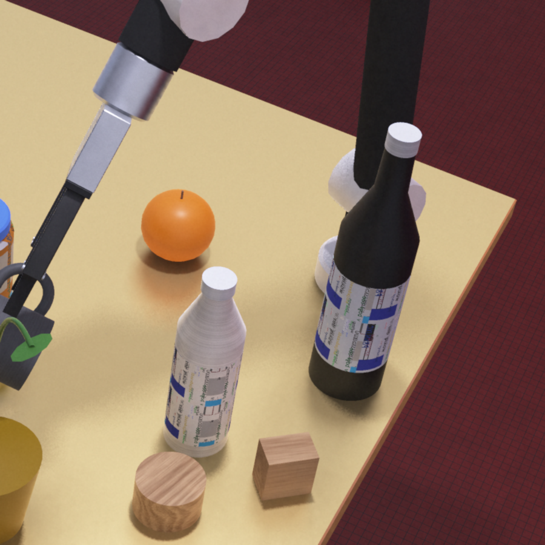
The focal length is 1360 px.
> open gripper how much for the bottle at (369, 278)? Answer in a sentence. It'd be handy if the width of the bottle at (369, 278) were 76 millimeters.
In reality, the bottle at (369, 278) is 73 millimeters wide.
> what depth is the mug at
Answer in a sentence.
The distance between the lens and the mug is 1127 millimeters.
